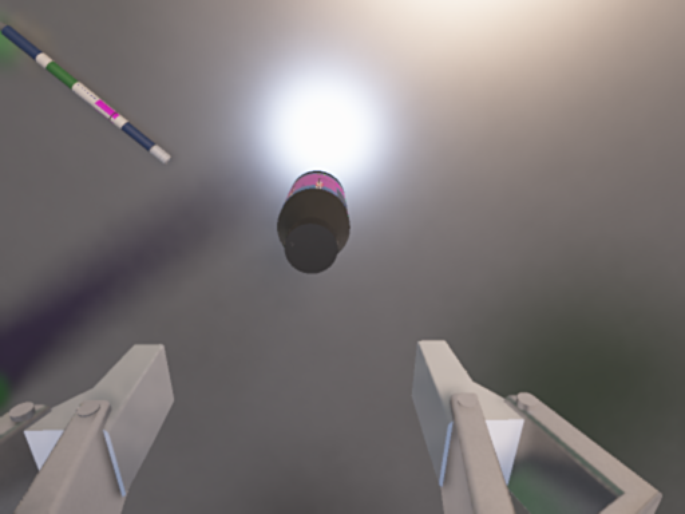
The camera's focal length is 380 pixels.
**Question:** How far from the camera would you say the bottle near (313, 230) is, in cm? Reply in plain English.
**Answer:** The depth of the bottle near (313, 230) is 21 cm.

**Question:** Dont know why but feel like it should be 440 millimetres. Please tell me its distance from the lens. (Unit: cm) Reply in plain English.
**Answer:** The distance from the camera to the bottle near (313, 230) is 21 cm.

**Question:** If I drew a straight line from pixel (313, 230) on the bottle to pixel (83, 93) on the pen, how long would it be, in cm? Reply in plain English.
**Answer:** A straight line from pixel (313, 230) on the bottle to pixel (83, 93) on the pen would be 22.7 cm long.

